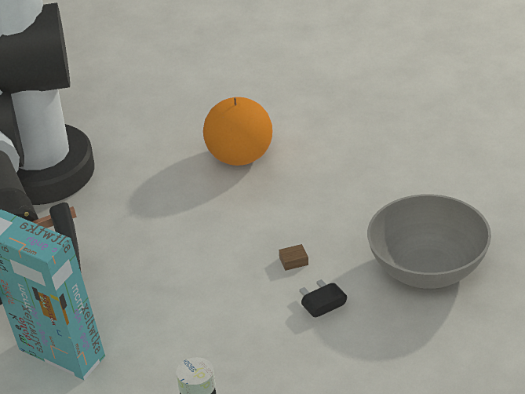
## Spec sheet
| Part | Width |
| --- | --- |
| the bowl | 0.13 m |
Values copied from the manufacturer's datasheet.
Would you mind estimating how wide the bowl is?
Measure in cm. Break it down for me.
True span ≈ 13.0 cm (from the question)
No estimate is needed, so the answer is 13.0 cm.
